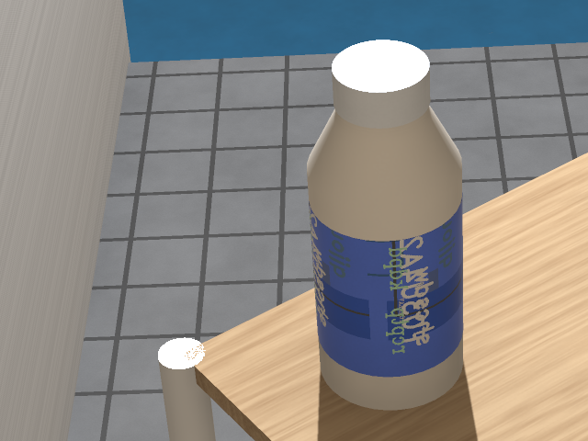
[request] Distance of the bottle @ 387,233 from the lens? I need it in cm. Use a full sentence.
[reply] Relative to the camera, the bottle @ 387,233 sits at a depth of 56.3cm.
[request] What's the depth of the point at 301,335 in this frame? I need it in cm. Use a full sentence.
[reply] The distance from the camera to the point at 301,335 is 64.1cm.
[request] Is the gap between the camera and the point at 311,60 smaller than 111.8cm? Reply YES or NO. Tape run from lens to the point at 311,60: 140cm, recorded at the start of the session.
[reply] NO
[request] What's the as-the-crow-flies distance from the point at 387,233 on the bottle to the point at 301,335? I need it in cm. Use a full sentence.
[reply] Between the point at 387,233 on the bottle and the point at 301,335, the distance is 9.2cm.
